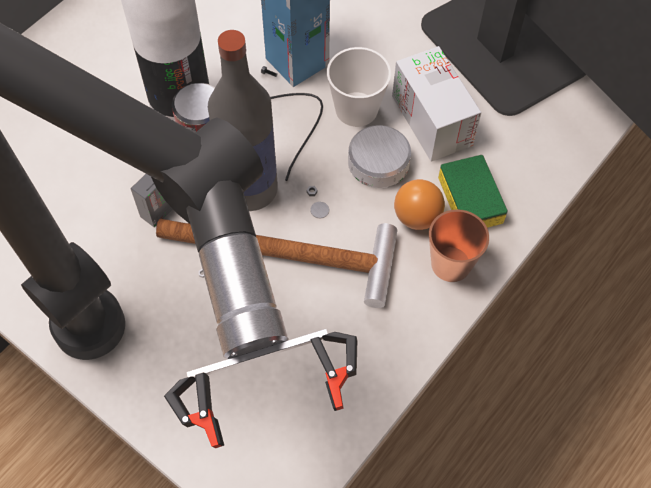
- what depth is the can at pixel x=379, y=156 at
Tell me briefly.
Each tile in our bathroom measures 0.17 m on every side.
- I'd estimate 1.239 m.
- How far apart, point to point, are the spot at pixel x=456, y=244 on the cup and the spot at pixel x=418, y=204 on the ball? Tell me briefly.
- Close to 0.079 m.
